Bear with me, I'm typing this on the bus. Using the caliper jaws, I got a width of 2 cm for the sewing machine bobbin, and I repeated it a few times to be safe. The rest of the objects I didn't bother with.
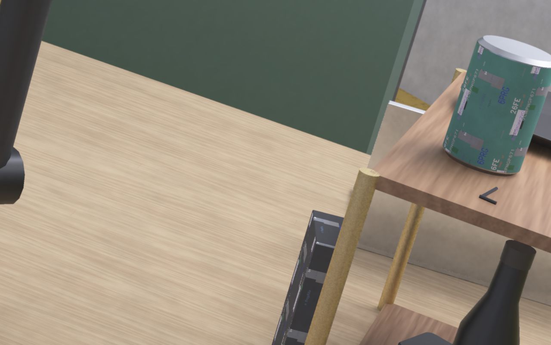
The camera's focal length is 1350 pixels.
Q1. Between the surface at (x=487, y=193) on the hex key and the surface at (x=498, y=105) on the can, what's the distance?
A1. ~8.8 cm

